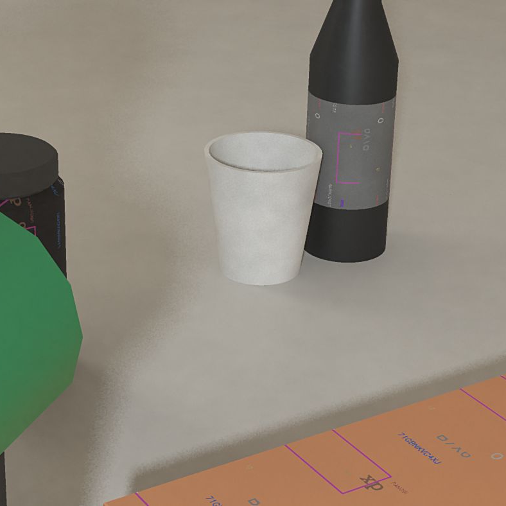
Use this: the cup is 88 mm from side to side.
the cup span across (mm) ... 88
